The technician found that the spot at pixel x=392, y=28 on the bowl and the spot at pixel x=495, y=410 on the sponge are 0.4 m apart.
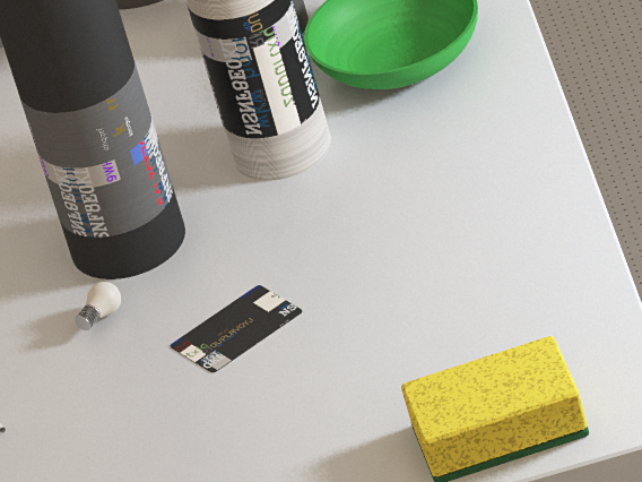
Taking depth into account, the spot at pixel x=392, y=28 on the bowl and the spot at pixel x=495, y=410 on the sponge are 0.4 m apart.
